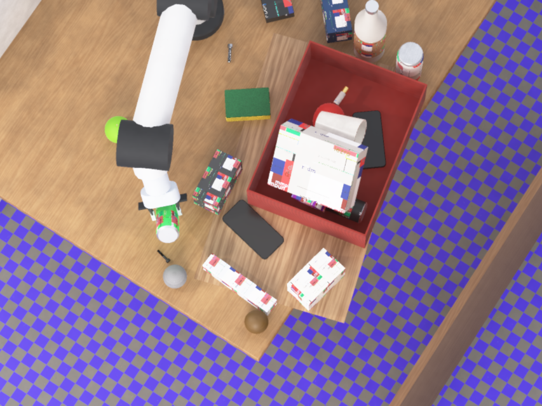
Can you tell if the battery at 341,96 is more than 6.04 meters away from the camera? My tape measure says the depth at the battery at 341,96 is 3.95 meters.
No.
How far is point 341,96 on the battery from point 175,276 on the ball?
0.44 meters.
